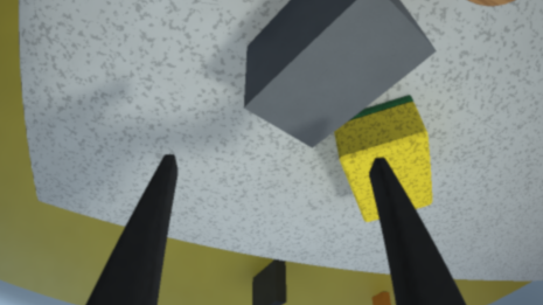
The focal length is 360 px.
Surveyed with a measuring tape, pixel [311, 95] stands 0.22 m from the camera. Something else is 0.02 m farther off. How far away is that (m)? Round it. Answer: 0.24
